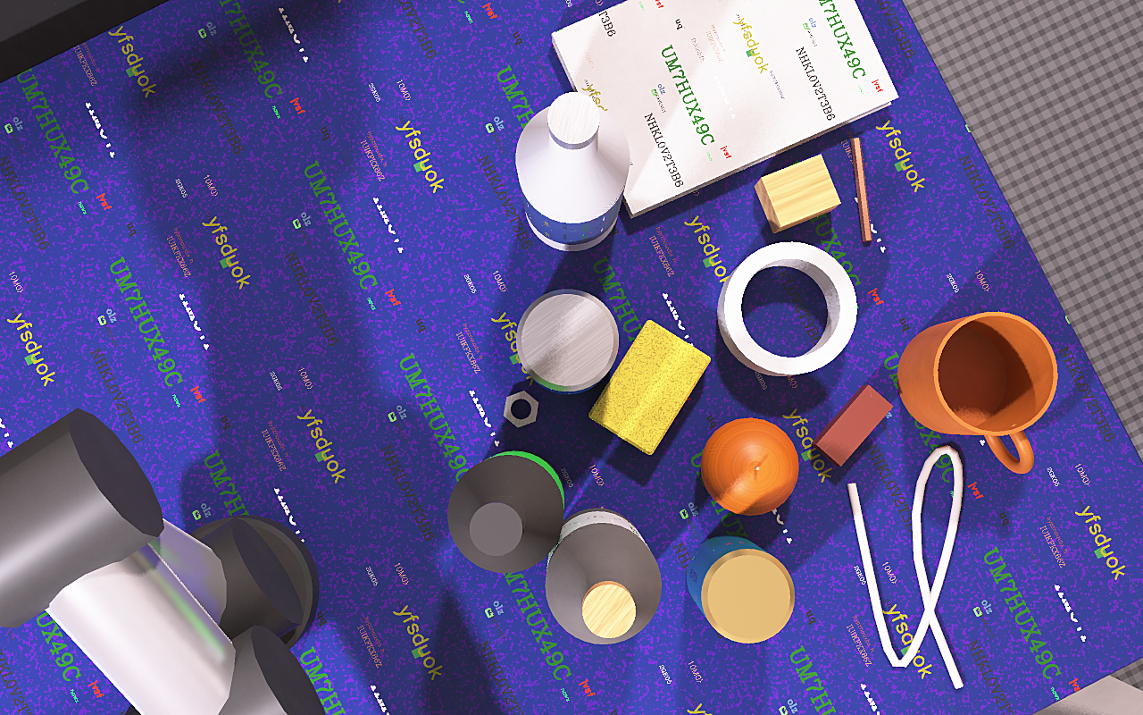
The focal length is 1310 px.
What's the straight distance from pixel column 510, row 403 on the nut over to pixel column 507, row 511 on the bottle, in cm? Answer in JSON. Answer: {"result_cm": 29.5}
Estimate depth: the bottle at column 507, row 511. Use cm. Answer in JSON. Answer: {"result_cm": 74}
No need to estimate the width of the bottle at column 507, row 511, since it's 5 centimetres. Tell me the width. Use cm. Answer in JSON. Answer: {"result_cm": 5}
